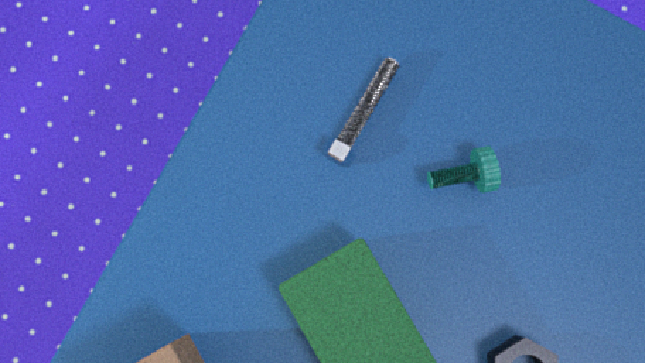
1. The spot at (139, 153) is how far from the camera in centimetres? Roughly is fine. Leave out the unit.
107
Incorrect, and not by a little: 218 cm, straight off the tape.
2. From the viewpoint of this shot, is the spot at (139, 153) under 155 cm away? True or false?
False.
